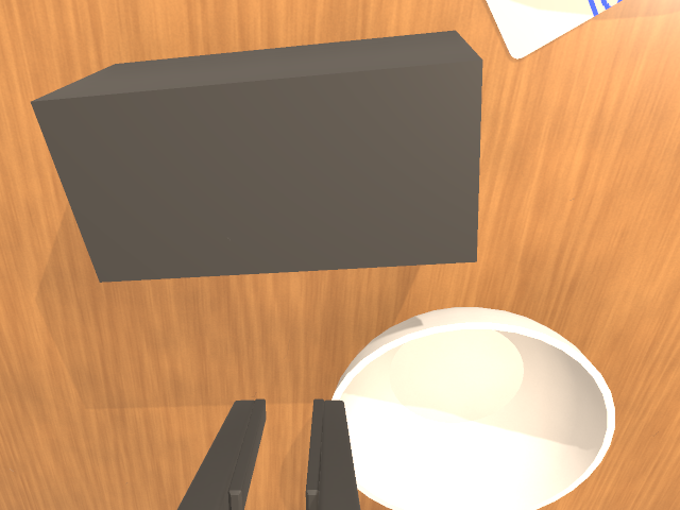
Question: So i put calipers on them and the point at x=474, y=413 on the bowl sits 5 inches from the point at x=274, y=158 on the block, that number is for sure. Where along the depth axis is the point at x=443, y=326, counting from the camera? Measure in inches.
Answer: 5.5 inches.

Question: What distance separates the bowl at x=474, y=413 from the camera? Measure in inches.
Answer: 7.5 inches.

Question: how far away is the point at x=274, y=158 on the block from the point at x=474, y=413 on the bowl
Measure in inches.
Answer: 5 inches.

